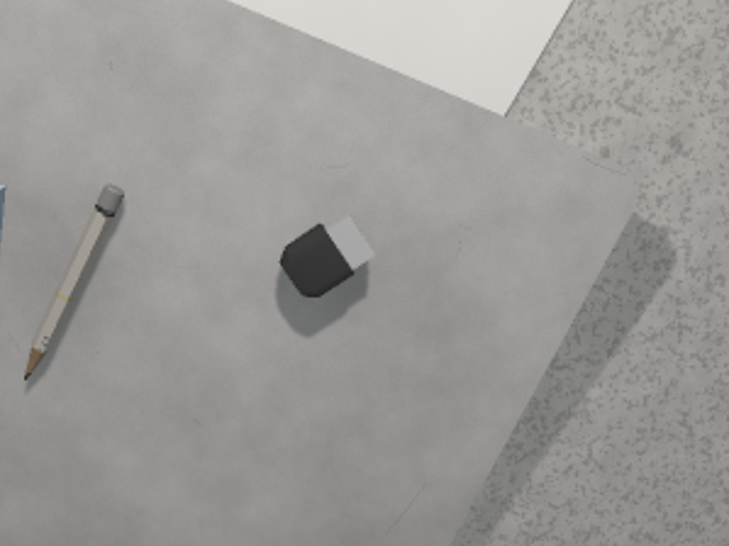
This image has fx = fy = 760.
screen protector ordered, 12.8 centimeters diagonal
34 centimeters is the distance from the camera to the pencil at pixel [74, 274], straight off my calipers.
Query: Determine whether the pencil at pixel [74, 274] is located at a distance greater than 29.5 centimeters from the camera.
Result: yes
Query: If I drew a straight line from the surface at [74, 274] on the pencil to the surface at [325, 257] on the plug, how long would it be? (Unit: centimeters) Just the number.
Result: 11.7
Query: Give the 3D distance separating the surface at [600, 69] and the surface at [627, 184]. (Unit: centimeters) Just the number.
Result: 93.7
